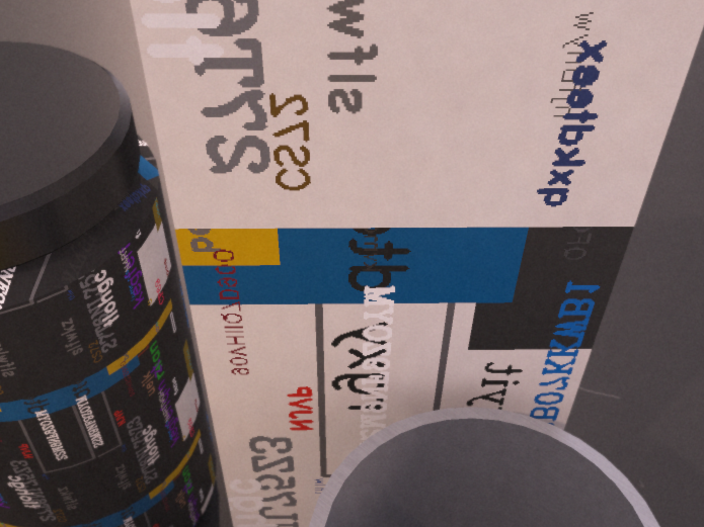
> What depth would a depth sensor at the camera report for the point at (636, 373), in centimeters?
About 30.7cm
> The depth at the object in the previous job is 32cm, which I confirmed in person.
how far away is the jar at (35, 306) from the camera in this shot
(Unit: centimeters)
About 16.1cm
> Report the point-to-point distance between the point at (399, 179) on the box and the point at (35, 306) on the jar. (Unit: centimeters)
About 7.8cm
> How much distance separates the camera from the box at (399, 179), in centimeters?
About 13.9cm
